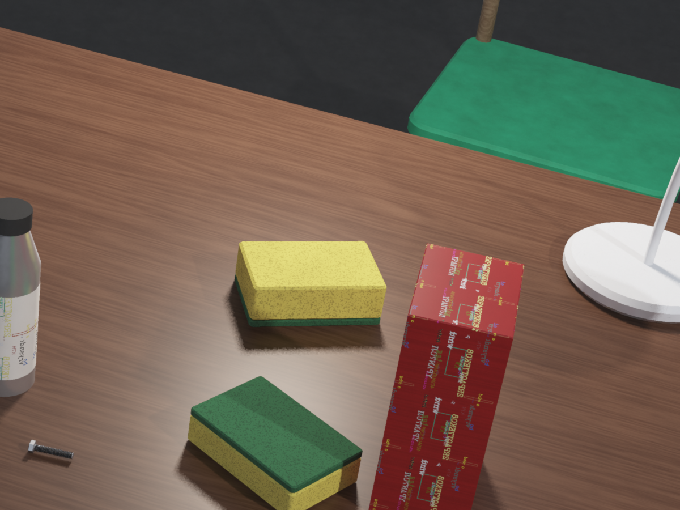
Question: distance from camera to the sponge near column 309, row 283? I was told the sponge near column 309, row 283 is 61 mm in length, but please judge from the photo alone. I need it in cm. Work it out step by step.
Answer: True size: about 12.3 cm
Opposite edges: (236, 284), (385, 284)
Size in pixels = 385 - 236 = 149 px
Focal length: about 1570 px
Distance = focal length * true size / size in pixels = 1570 * 12.3 / 149 = 129.6 cm
